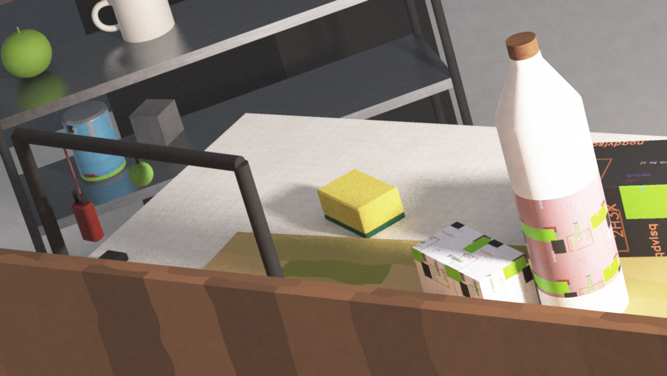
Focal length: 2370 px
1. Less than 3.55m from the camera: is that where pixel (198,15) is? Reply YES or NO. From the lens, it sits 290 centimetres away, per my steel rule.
YES.
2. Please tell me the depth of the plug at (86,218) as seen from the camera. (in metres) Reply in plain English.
In camera coordinates, the plug at (86,218) has a depth of 2.06m.
